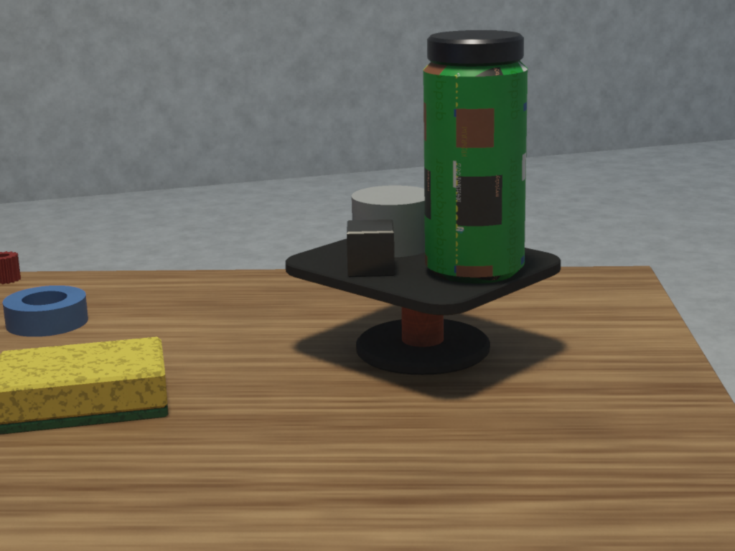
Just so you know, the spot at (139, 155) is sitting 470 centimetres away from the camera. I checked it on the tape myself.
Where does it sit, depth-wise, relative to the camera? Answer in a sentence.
Seen from the camera, the spot at (139, 155) lies at a depth of 470 centimetres.
